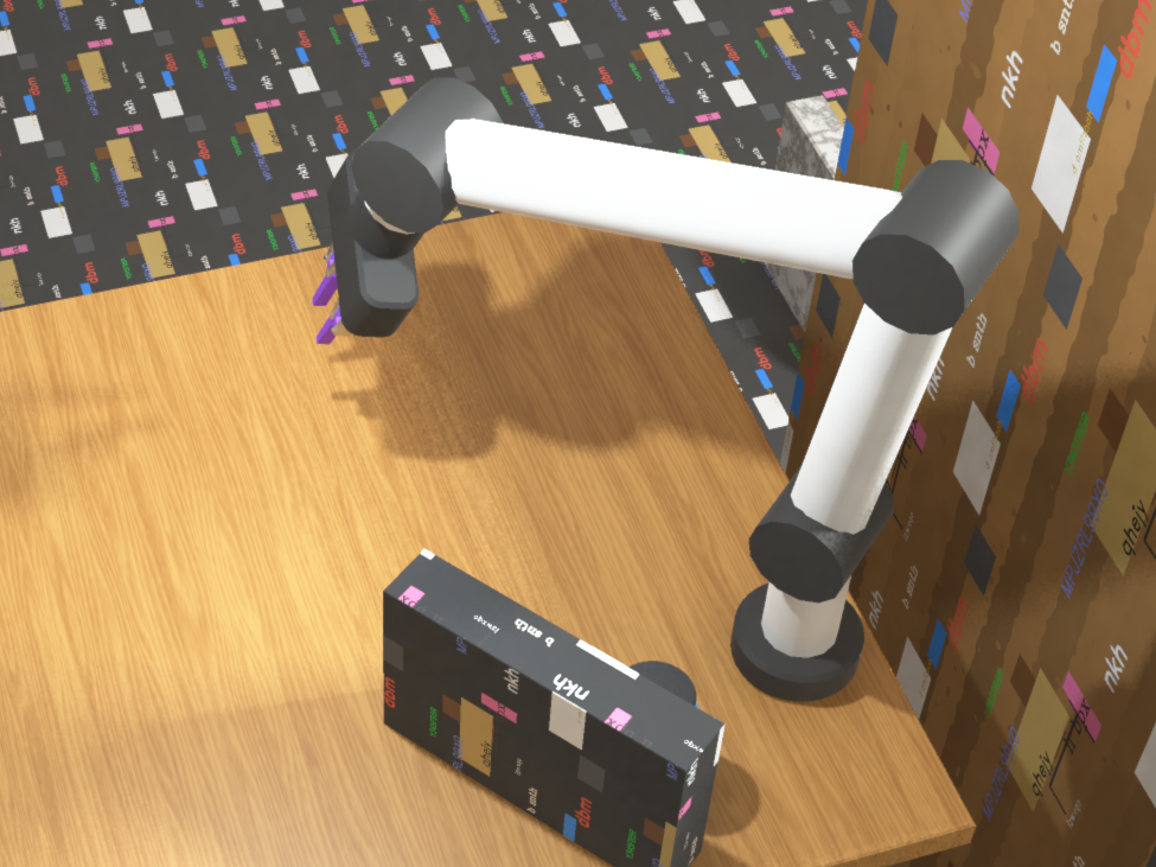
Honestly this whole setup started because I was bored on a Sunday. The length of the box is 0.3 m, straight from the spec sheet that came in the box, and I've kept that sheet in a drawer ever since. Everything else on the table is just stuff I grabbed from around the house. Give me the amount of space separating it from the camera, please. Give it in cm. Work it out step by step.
Actual size ≈ 30.0 cm (from the question)
Opposite edges: (383, 617), (706, 818)
Size in the image = √((706 − 383)² + (818 − 617)²) = 380 px
Focal length ≈ 2300 px
Distance = focal length × actual size / size in the image = 2300 × 30.0 / 380 = 181.6 cm
